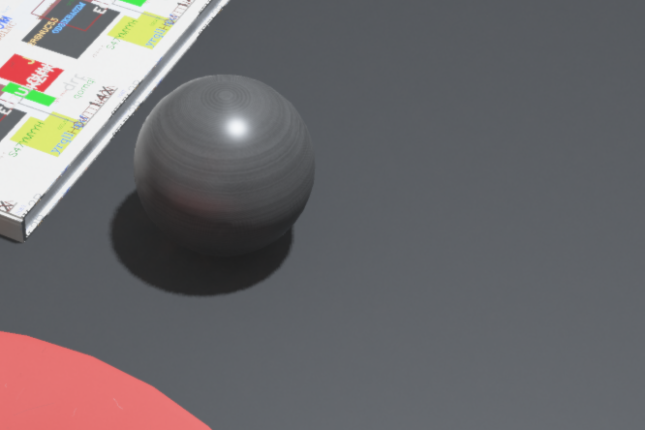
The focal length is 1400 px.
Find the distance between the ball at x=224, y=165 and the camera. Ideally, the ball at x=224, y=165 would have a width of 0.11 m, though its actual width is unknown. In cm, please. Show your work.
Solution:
True size ≈ 5.5 cm
Edge pixels: (134, 165), (314, 165)
Size in the image = 314 - 134 = 180 px
Distance = focal length × true size / size in the image = 1400 × 5.5 / 180 = 42.8 cm
